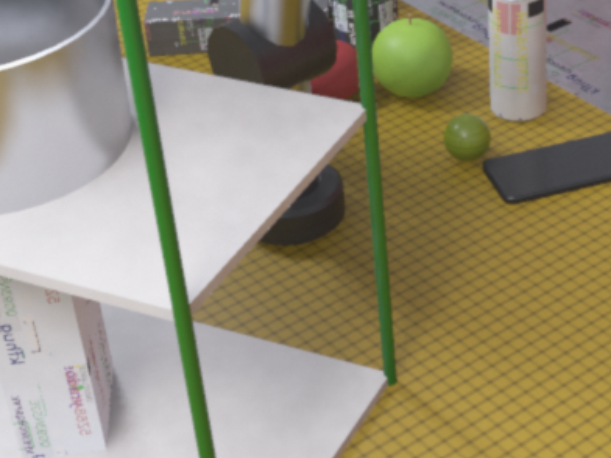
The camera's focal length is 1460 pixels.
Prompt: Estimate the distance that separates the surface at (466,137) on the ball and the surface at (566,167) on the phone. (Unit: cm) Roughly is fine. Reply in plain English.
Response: About 9 cm.

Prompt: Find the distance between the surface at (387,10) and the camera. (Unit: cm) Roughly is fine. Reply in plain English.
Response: About 146 cm.

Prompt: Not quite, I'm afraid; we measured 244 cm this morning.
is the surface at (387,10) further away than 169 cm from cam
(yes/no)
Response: Yes

